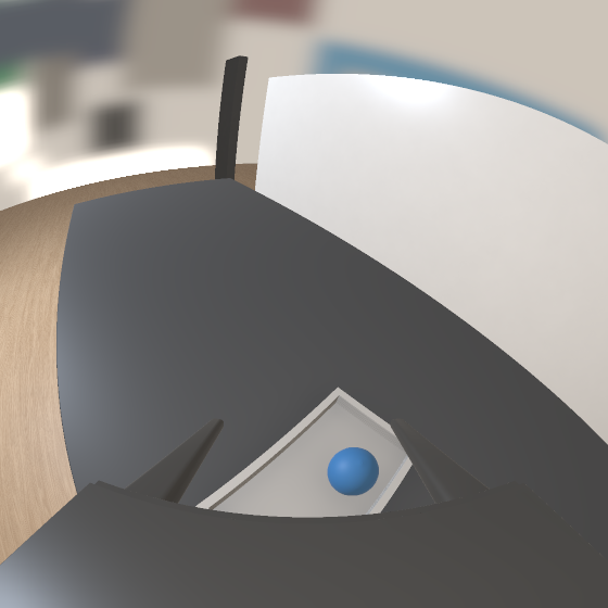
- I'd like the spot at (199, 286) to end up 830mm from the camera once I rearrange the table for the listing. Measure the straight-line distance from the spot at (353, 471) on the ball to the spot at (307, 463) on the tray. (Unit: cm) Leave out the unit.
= 5.4
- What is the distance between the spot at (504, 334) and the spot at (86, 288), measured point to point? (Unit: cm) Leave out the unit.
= 79.8
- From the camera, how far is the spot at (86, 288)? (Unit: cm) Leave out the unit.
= 35.5
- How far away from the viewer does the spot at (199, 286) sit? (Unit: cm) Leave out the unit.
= 40.6
